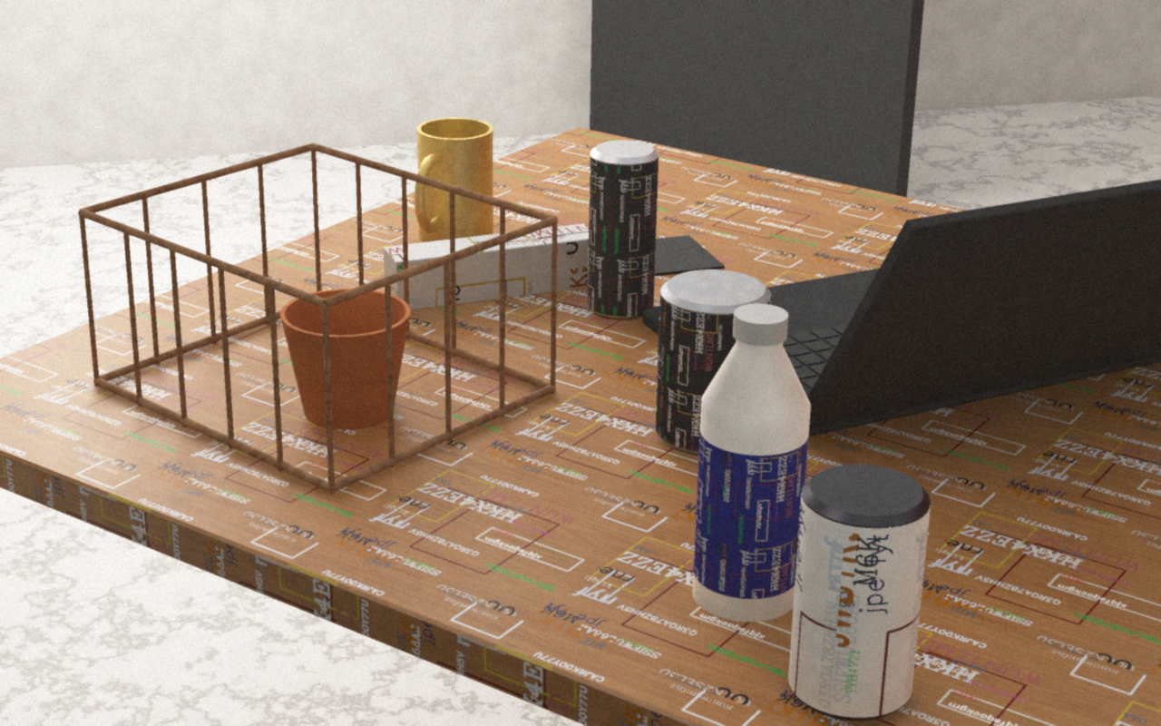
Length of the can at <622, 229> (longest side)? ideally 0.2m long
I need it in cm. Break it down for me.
Depth ≈ 149.7 cm
Edge pixels: (621, 320), (624, 141)
Size in pixels = √((624 − 621)² + (320 − 141)²) = 179 px
Focal length ≈ 1920 px
Physical size = depth × size in pixels ÷ focal length = 149.7 × 179 ÷ 1920 = 14.0 cm
